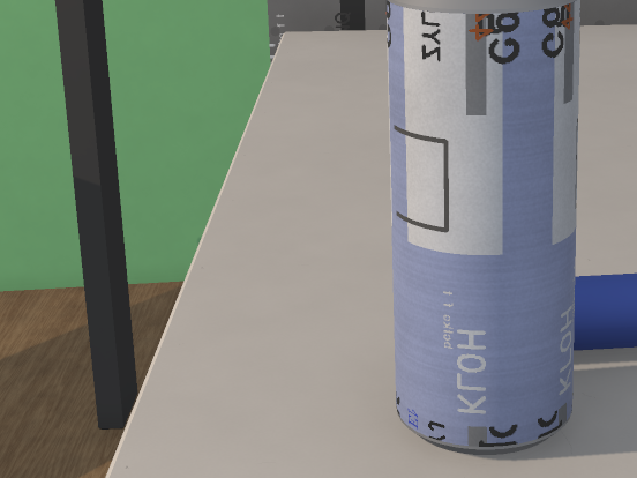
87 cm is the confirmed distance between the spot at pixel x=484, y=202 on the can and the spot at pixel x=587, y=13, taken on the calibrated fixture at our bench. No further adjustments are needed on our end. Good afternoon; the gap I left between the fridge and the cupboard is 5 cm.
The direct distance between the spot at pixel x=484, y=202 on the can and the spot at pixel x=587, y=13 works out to 87 cm.
